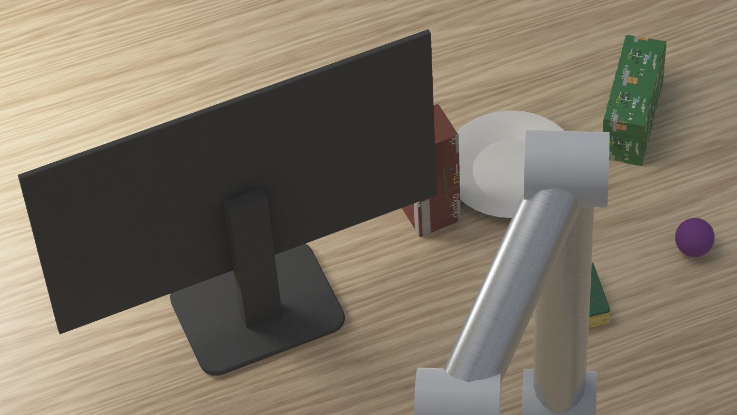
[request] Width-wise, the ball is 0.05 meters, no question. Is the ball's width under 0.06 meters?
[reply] yes
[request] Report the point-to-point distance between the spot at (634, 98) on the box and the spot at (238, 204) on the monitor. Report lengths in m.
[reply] about 0.59 meters
